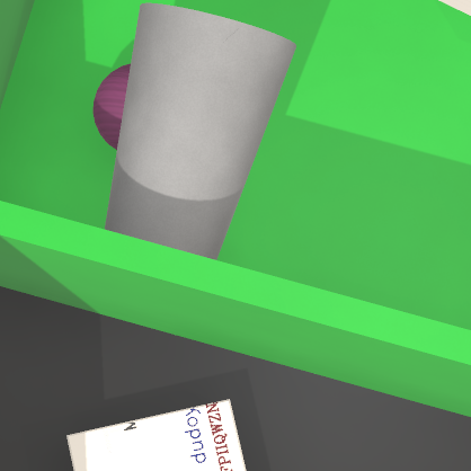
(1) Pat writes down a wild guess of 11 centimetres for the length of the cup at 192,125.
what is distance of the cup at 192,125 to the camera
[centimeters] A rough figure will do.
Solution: Approximately 86 centimetres.
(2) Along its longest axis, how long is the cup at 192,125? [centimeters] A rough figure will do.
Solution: Approximately 10 centimetres.
